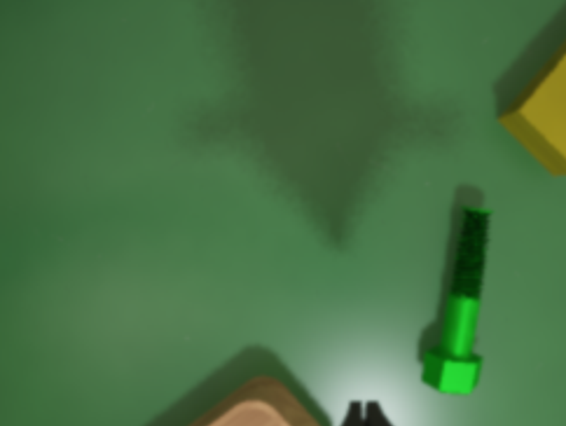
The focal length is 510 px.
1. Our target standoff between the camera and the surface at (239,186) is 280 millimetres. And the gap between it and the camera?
239 millimetres
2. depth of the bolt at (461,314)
210 millimetres
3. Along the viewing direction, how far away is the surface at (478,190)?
227 millimetres
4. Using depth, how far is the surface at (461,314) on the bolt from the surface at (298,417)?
90 millimetres
